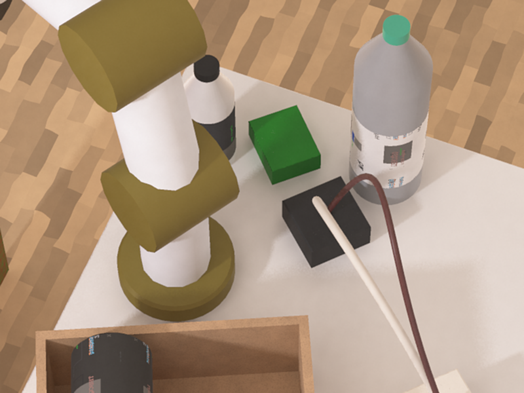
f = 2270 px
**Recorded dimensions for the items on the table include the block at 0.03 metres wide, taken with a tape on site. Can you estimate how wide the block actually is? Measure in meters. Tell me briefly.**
0.03 metres

